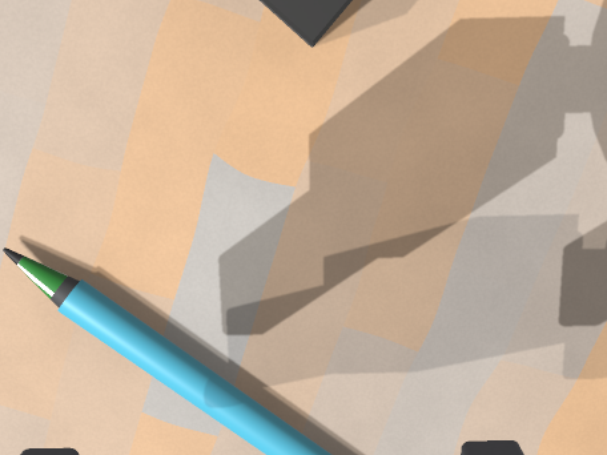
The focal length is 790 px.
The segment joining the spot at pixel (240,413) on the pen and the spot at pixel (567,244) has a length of 9.4 cm.
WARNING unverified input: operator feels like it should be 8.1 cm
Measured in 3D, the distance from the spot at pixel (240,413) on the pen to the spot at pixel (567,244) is 9.4 cm.
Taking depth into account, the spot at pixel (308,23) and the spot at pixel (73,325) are 10.3 cm apart.
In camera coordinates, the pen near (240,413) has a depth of 19.9 cm.
